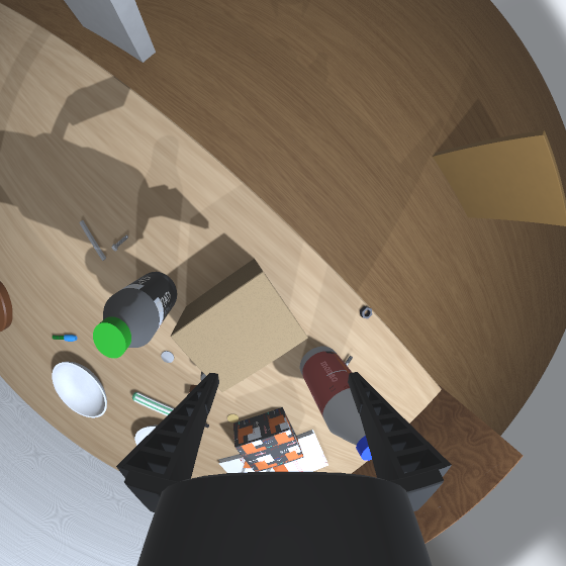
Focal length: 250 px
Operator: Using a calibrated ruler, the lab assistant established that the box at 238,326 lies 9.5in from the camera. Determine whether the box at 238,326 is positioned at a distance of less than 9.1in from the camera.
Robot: No.
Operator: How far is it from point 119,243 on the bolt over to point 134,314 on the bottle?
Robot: About 5.7in.
